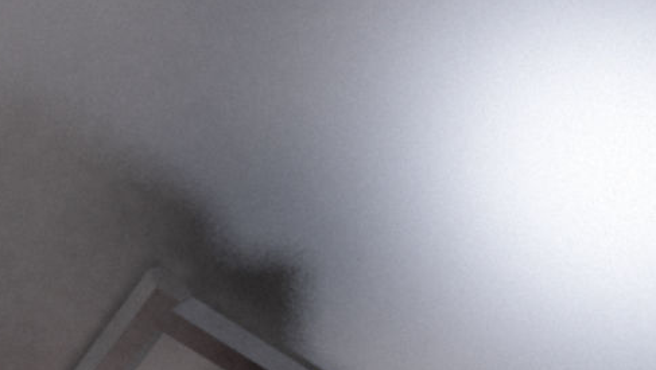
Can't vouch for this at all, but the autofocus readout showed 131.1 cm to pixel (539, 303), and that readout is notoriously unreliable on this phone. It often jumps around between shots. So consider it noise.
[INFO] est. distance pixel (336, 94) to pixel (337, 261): 3.1 cm
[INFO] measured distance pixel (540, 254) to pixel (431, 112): 3.5 cm
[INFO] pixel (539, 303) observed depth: 14.1 cm
